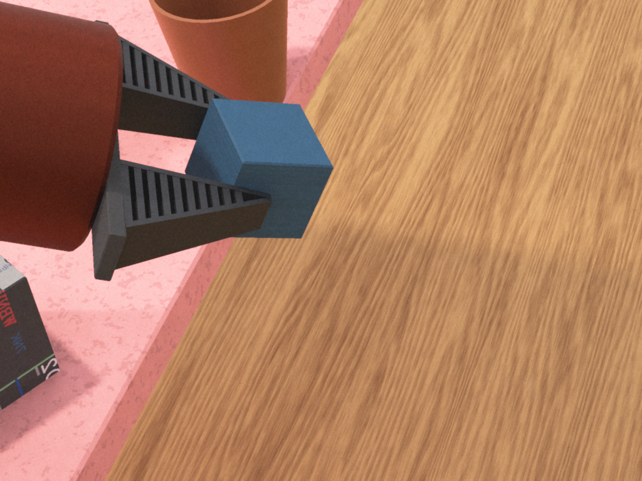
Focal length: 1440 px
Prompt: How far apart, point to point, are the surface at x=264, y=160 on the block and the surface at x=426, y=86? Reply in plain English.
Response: The Euclidean distance from the surface at x=264, y=160 on the block to the surface at x=426, y=86 measures 61.3 inches.

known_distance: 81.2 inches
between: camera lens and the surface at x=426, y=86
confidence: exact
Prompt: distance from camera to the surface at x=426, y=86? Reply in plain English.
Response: The camera sees the surface at x=426, y=86 at a depth of 81.2 inches.

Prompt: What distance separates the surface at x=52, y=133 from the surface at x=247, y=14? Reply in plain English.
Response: The 3D distance between the surface at x=52, y=133 and the surface at x=247, y=14 comes to 14.9 inches.

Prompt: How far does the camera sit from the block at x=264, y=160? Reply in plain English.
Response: The distance from the camera to the block at x=264, y=160 is 20.7 inches.

